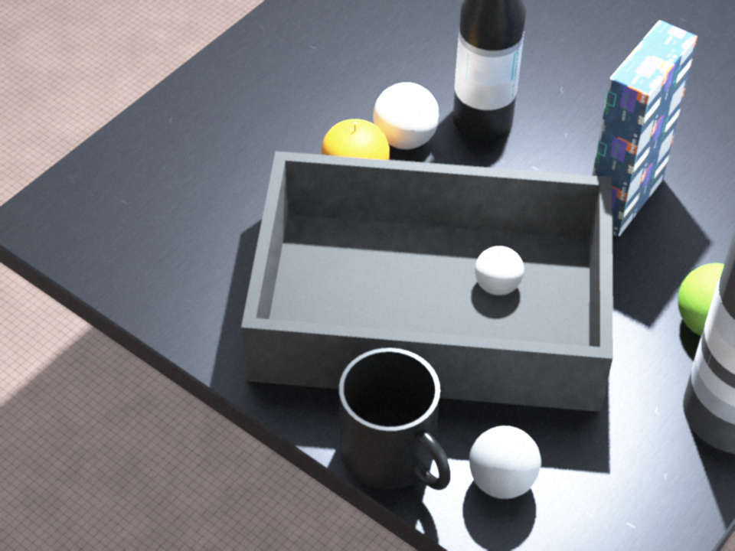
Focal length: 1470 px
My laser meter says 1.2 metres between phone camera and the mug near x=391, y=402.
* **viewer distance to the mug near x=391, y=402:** 1.2 metres
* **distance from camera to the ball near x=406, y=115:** 1.357 metres
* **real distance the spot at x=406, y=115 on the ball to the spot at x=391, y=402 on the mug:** 0.296 metres
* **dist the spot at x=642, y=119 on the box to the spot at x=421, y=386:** 0.291 metres
